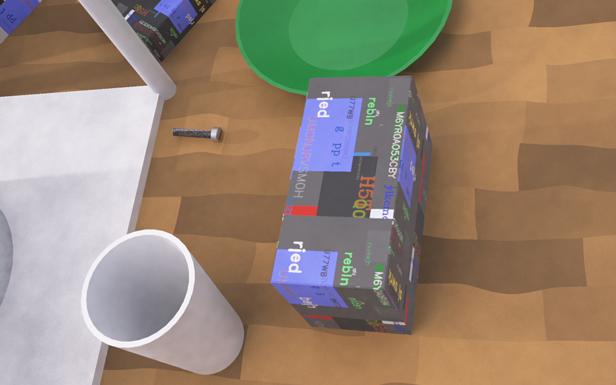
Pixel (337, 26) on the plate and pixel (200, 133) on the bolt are 13 centimetres apart.
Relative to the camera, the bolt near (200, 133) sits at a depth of 55 centimetres.
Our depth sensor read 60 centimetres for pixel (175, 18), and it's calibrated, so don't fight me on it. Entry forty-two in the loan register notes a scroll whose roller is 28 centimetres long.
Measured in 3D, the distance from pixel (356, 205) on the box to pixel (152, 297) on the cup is 14 centimetres.
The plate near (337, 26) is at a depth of 57 centimetres.
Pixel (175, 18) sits 60 centimetres from the camera.
